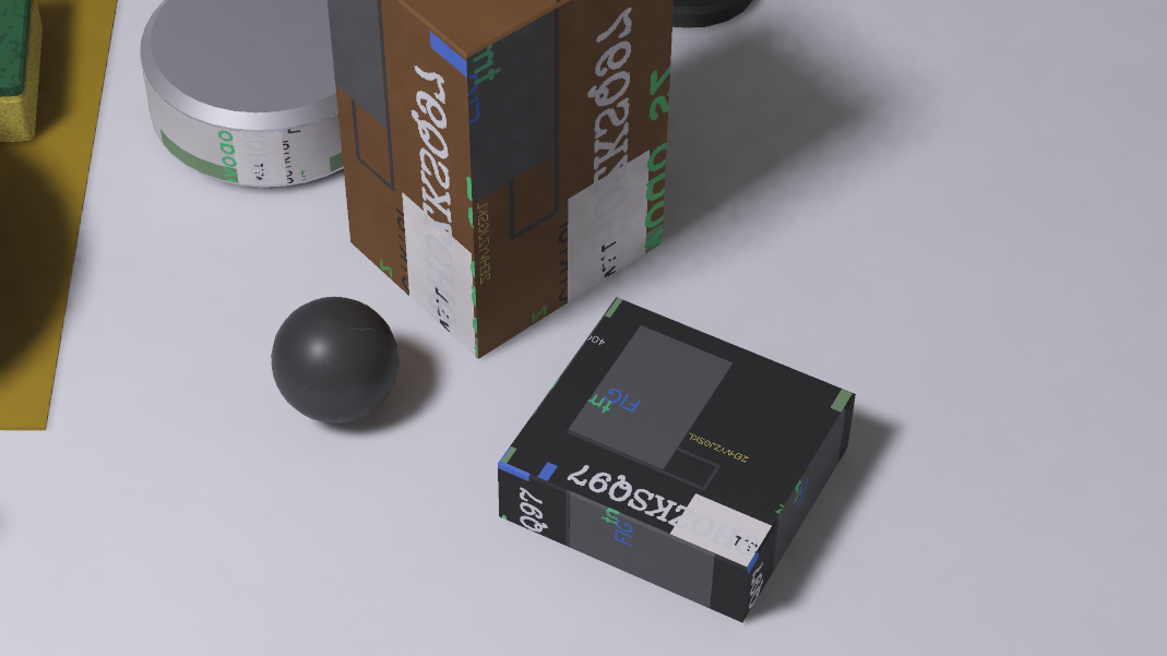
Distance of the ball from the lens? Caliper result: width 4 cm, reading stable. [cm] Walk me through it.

True size ≈ 4.0 cm, as given
Endpoints: (271, 360), (397, 360)
Apparent size = 397 - 271 = 126 px
Focal length ≈ 2440 px
Depth = focal length · true size / apparent size = 2440 · 4.0 / 126 = 77.5 cm
